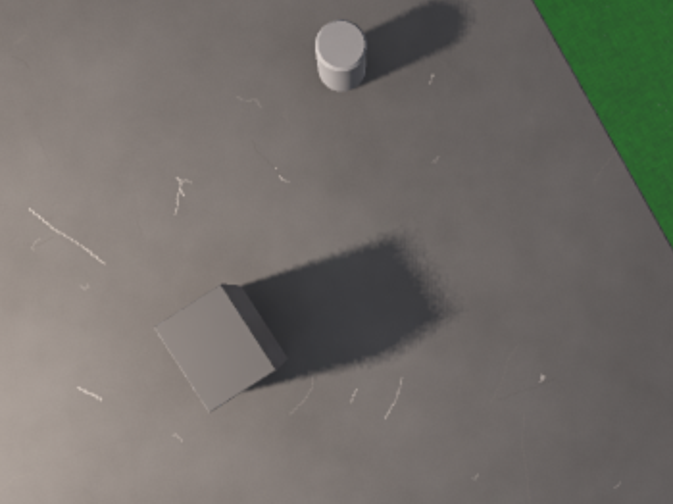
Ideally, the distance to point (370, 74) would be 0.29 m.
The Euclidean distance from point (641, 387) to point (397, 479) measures 0.13 m.
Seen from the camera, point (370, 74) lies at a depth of 0.3 m.
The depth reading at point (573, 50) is 1.06 m.
